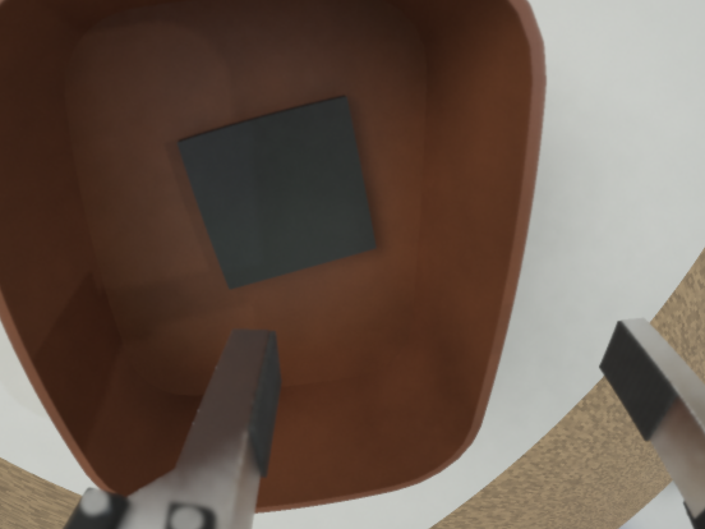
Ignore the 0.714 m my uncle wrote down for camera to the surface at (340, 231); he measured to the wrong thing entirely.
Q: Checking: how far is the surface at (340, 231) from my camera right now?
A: ~0.151 m.
